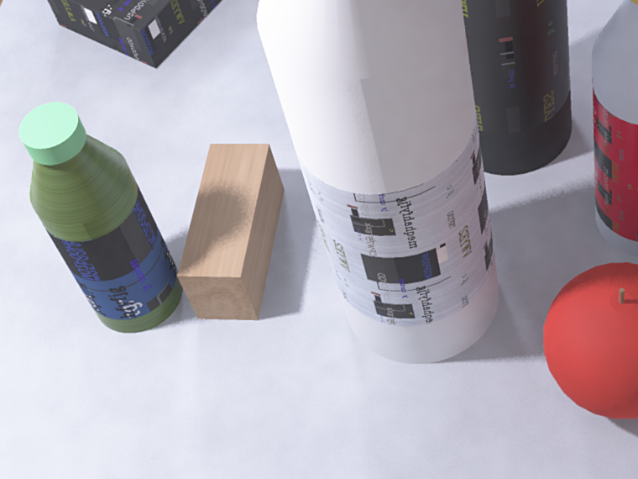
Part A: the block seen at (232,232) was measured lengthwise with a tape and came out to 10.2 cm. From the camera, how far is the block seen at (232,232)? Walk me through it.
True size = 10.2 cm (as stated)
Edge pixels: (213, 318), (248, 143)
Size in the image = sqrt((248 - 213)**2 + (318 - 143)**2) = 178 px
Focal length ~ 1300 px
Depth = focal length * true size / size in the image = 1300 * 10.2 / 178 = 74.5 cm
